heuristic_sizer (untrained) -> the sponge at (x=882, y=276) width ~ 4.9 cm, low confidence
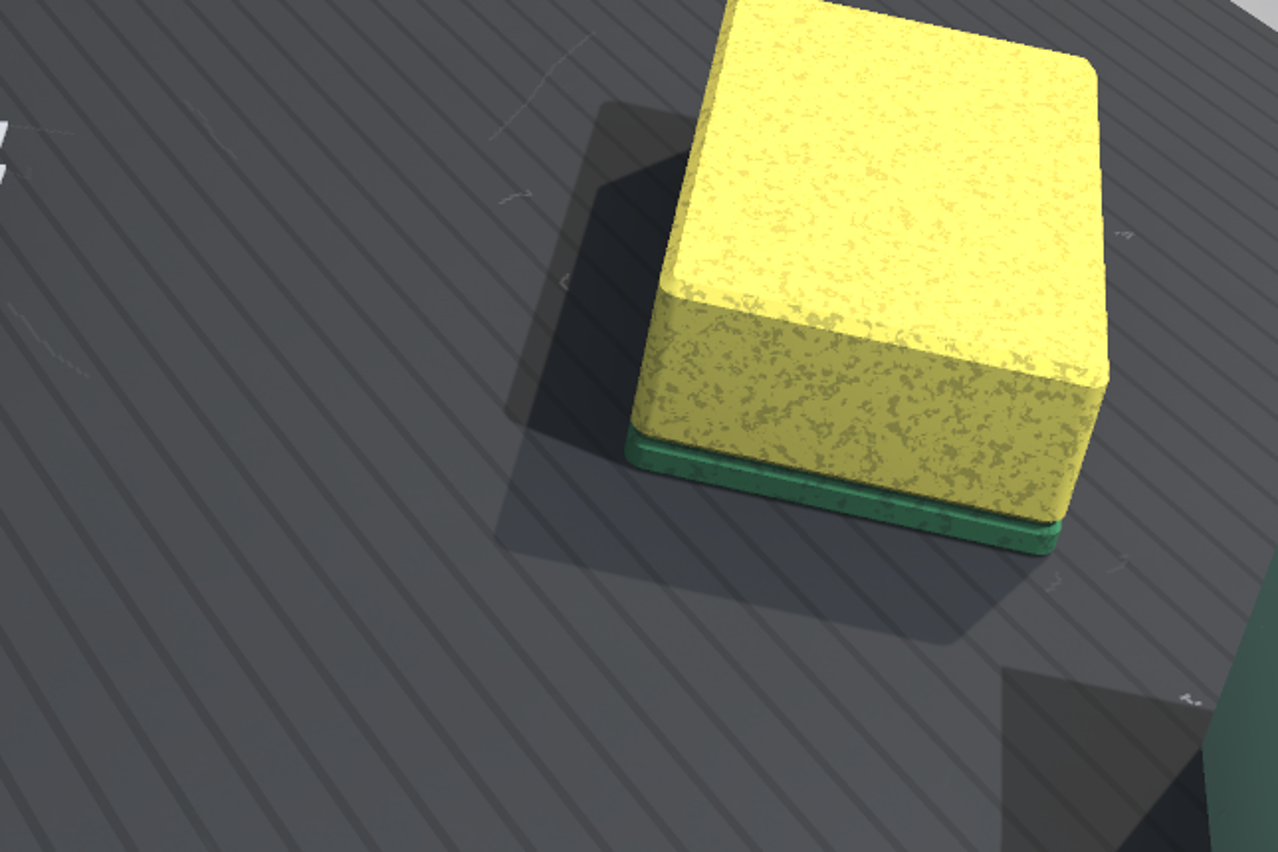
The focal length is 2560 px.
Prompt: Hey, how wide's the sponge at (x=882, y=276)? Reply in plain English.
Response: I'd say 7.2 cm.

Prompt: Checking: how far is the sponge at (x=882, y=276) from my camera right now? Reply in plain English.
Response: The camera is 41.7 cm from the sponge at (x=882, y=276).

